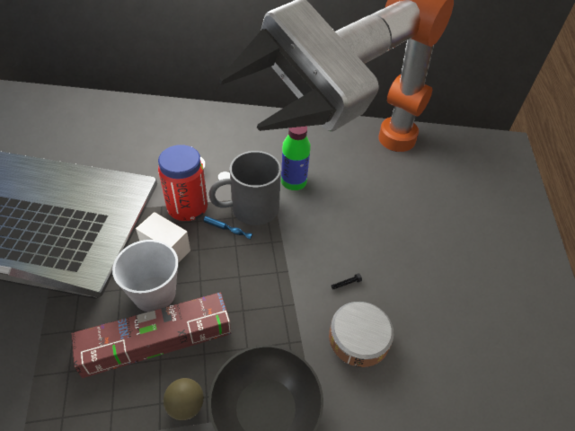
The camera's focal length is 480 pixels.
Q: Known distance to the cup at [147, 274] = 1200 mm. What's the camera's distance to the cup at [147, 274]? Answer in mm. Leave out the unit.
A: 1200
